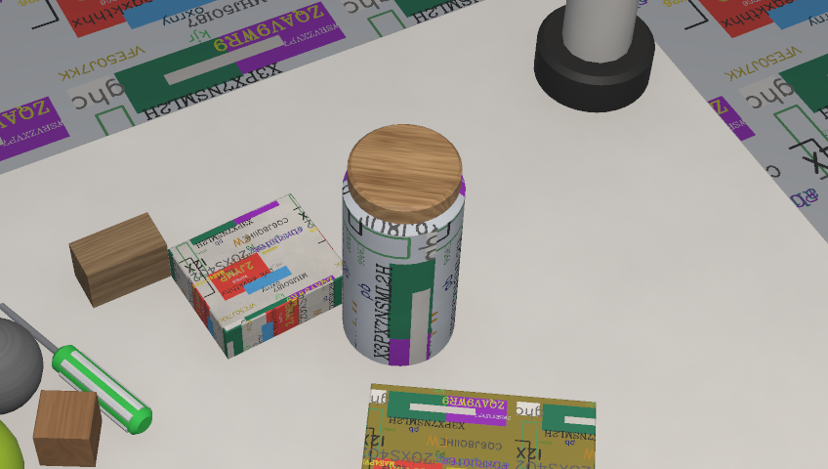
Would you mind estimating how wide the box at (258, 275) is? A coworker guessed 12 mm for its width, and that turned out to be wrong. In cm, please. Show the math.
Distance from the camera ≈ 107.8 cm
Edges: (192, 306), (326, 241)
Span in pixels = √((326 − 192)² + (306 − 241)²) = 149 px
Focal length ≈ 1760 px
Actual span = distance from the camera × span in pixels ÷ focal length = 107.8 × 149 ÷ 1760 = 9.1 cm
